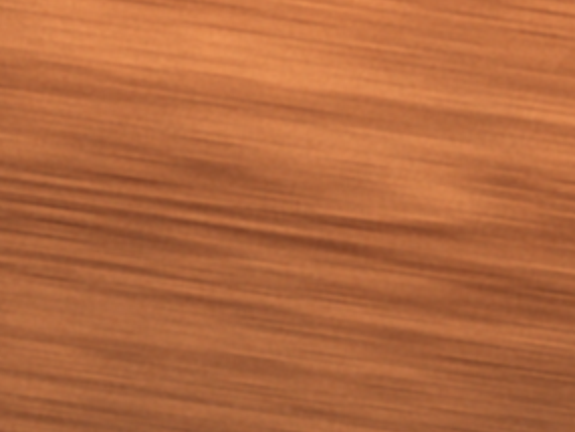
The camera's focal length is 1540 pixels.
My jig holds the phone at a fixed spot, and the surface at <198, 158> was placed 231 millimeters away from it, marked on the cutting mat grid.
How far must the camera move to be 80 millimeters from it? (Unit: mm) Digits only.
151
